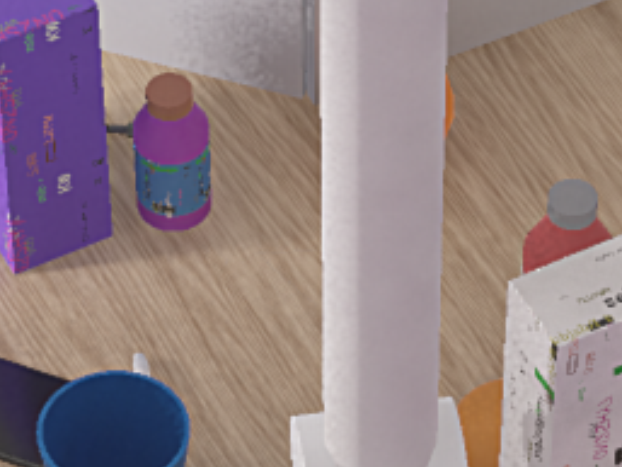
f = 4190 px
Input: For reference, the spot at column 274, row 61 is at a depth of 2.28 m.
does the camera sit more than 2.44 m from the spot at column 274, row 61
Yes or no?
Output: no
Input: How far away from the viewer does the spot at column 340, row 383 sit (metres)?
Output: 1.84
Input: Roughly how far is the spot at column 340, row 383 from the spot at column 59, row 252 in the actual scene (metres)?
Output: 0.41
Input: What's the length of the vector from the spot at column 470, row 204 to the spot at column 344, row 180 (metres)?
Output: 0.51
